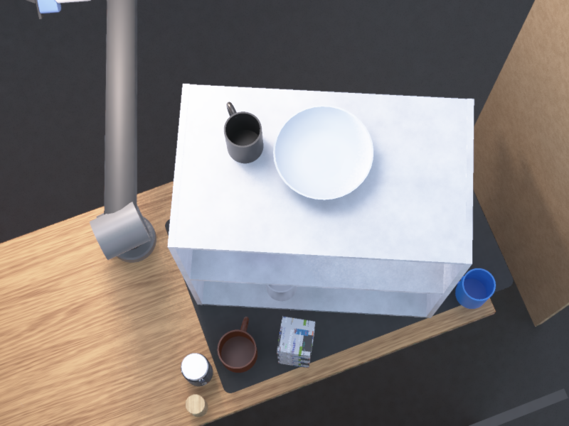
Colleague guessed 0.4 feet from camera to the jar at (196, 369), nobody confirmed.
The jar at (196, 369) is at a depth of 7 feet.
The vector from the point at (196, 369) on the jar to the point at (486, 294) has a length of 2.2 feet.
